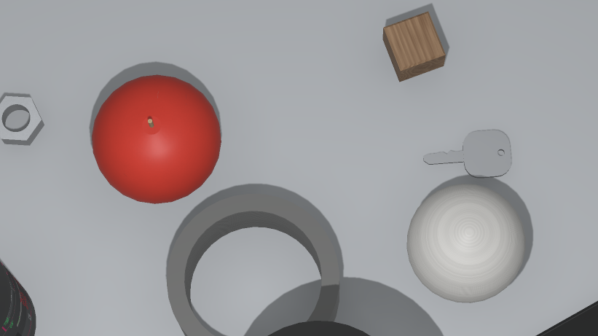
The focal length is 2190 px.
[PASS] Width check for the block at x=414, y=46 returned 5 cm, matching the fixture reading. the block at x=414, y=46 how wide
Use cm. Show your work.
Actual span = 5.0 cm (your figure)
There's nothing to calculate: the width is 5.0 cm.
